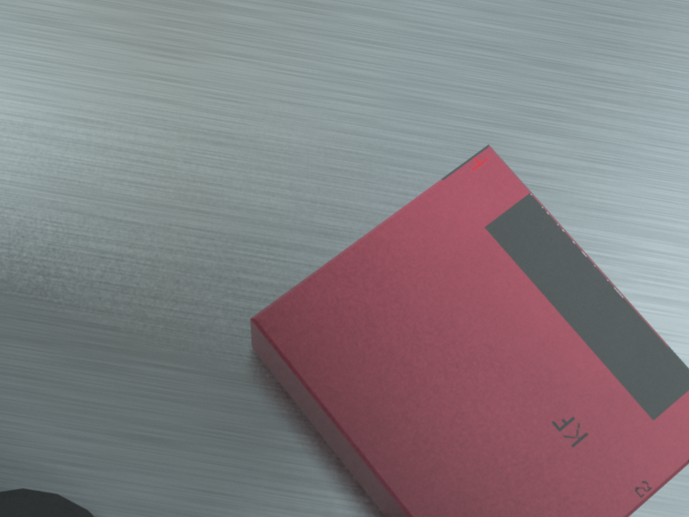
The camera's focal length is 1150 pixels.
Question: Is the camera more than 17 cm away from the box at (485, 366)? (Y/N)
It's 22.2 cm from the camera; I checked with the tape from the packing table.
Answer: Y.

